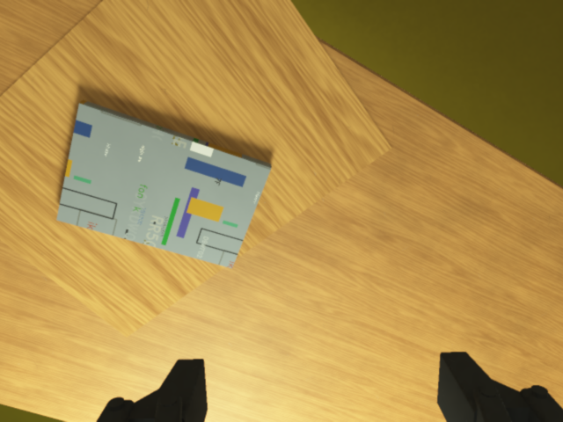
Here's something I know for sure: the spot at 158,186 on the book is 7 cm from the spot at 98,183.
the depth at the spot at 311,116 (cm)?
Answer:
The camera is separated from the spot at 311,116 by 53.8 cm.
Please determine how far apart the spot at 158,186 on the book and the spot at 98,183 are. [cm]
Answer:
Measured in 3D, the distance from the spot at 158,186 on the book to the spot at 98,183 is 7 cm.
